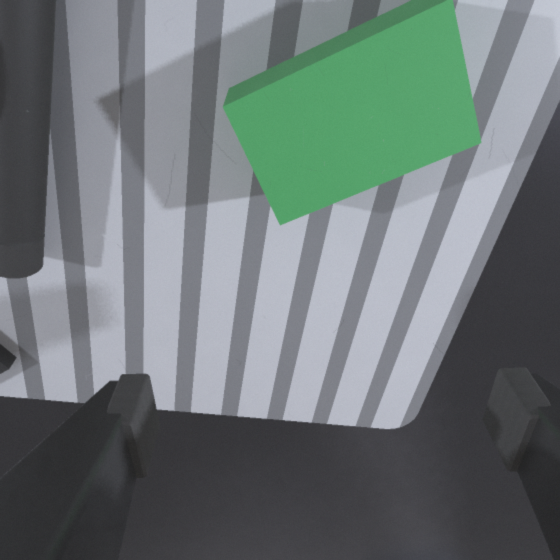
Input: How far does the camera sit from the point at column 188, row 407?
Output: 21.1cm
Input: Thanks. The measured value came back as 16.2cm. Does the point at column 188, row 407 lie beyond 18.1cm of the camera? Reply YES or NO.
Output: NO
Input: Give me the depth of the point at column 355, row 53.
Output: 8.6cm
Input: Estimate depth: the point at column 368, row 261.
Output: 13.3cm
